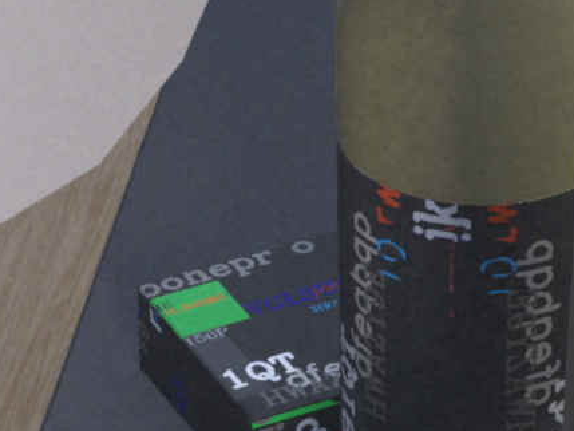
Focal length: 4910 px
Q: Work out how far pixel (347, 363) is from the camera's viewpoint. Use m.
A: about 1.32 m
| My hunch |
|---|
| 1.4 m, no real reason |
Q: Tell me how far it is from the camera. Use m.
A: about 1.32 m
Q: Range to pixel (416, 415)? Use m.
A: about 1.3 m
